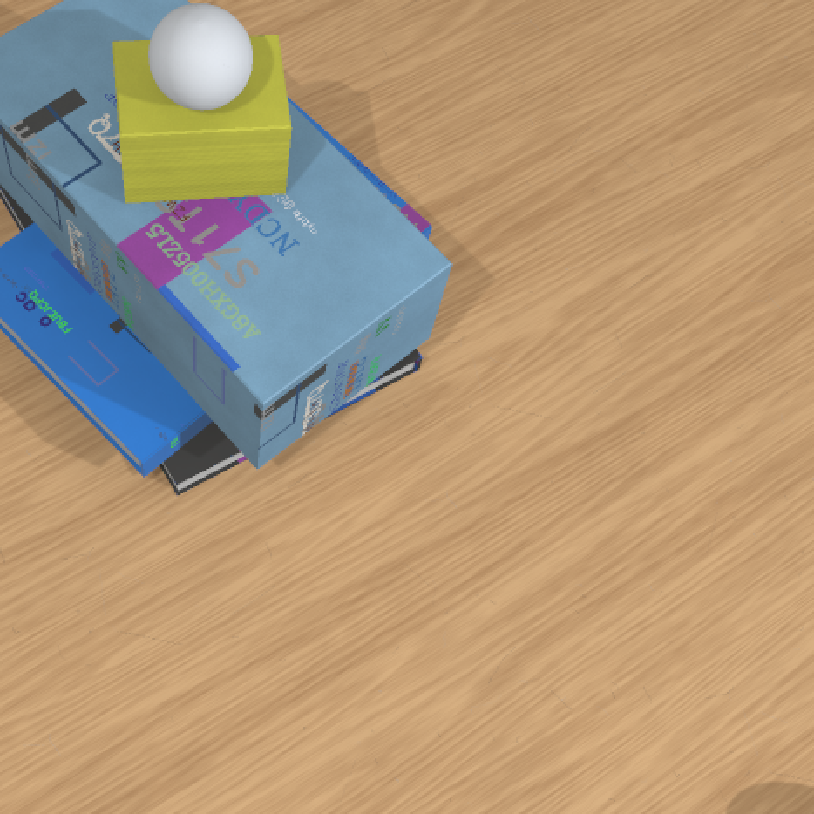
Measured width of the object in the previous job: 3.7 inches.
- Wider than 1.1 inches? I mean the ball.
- Yes
